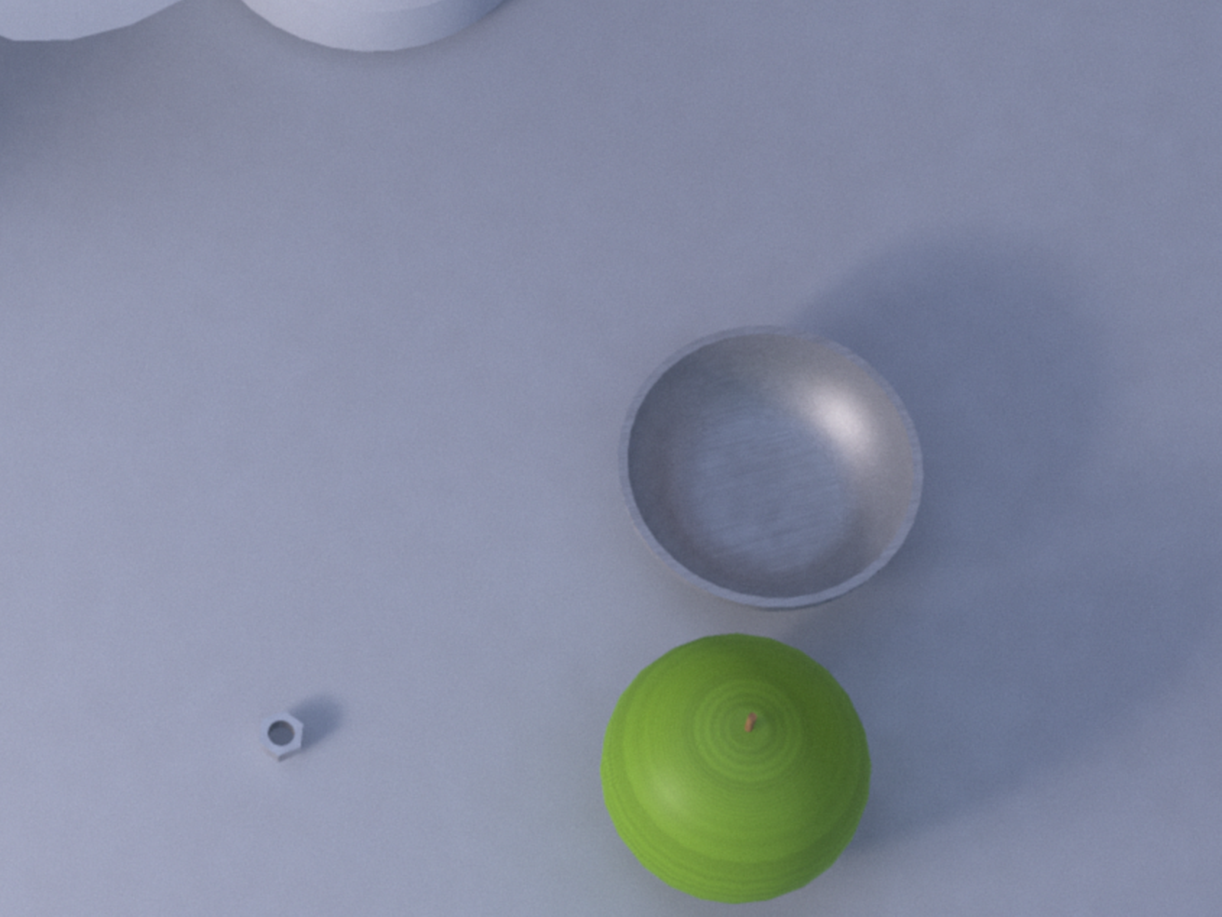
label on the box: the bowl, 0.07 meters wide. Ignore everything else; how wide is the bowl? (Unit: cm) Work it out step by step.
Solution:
Actual size ≈ 7.0 cm (your figure)
No estimate is needed, so the answer is 7.0 cm.
